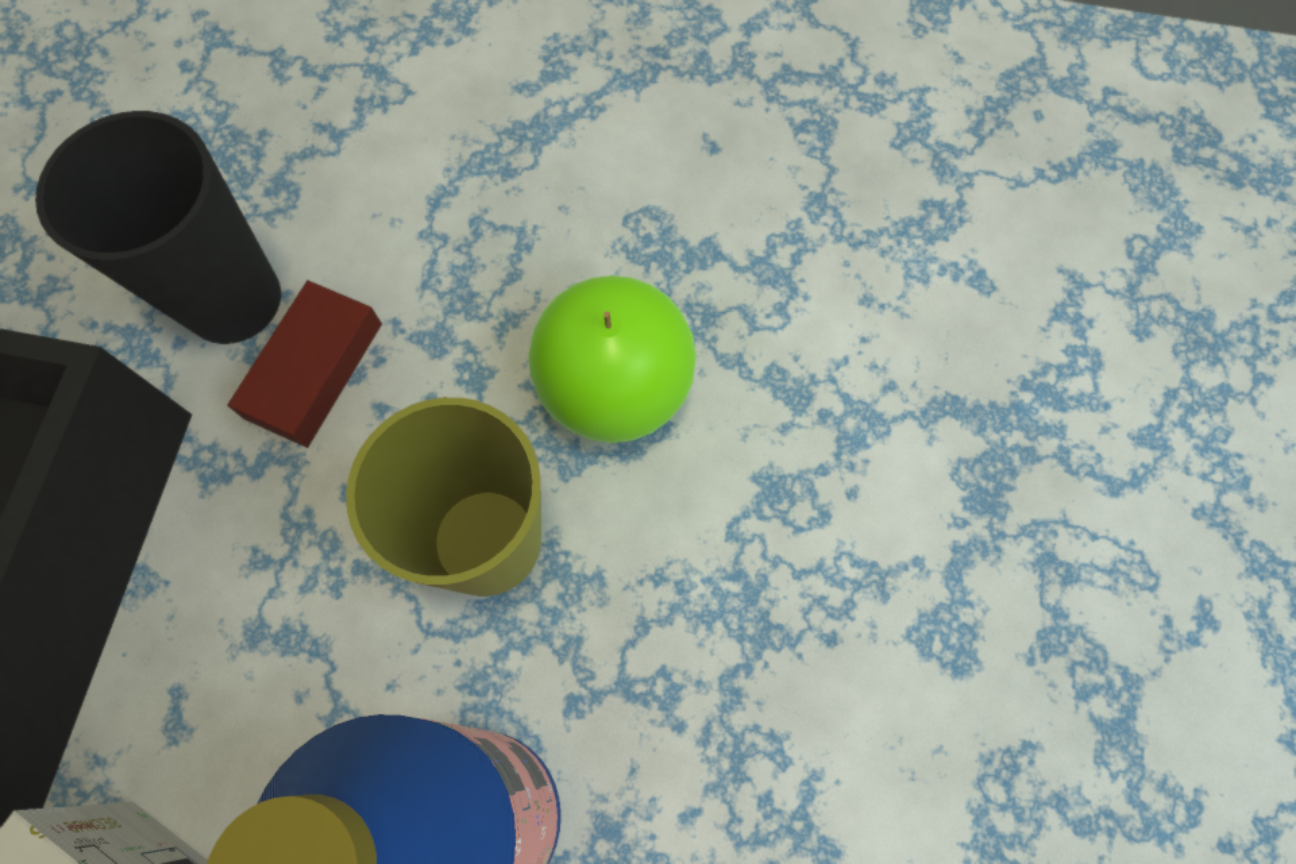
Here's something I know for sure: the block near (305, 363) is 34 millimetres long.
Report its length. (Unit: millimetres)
Along its longest axis, the block near (305, 363) measures 34 millimetres.
